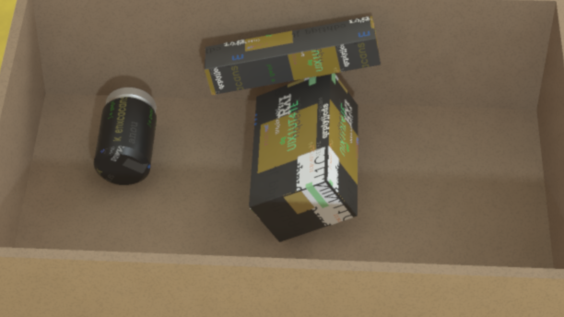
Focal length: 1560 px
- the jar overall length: 0.11 meters.
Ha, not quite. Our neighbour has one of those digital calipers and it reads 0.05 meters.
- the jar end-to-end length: 0.05 meters.
